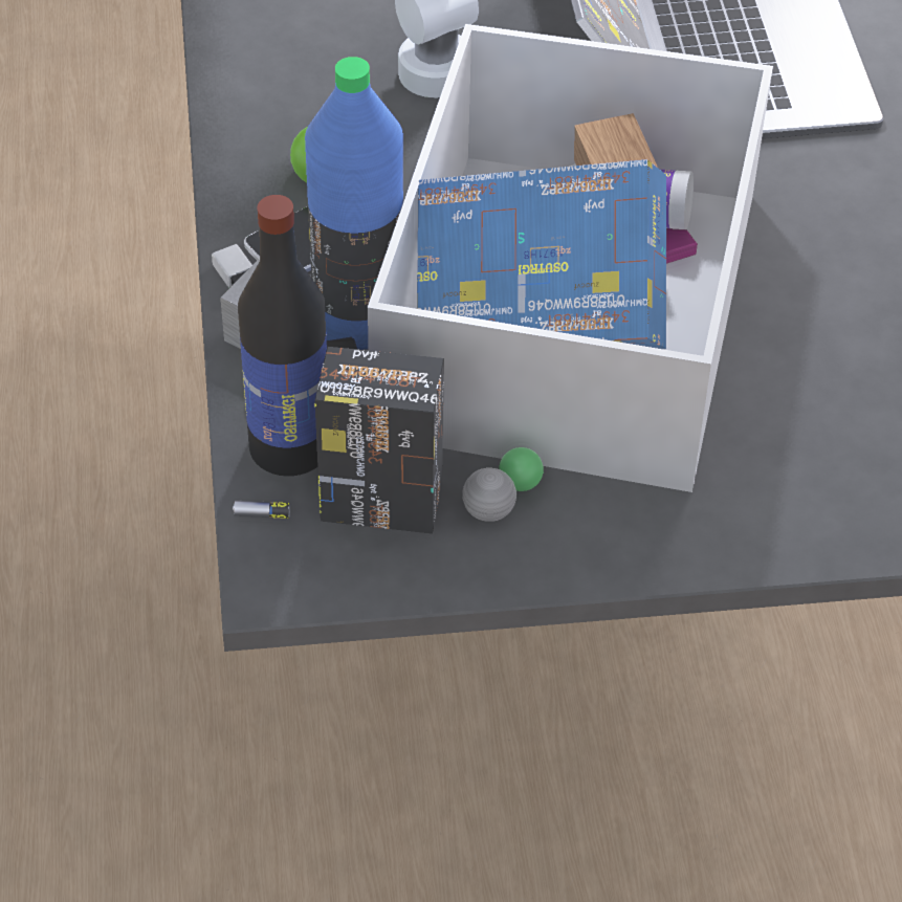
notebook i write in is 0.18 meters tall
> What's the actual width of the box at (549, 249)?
0.15 meters
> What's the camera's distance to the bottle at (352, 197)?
About 2.03 meters from the camera.
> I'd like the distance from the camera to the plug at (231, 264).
Its depth is about 2.24 meters.
